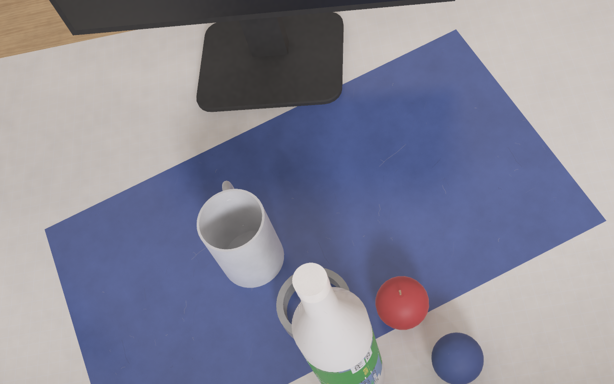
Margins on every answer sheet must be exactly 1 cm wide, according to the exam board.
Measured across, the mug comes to 8 cm.
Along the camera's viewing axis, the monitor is 114 cm out.
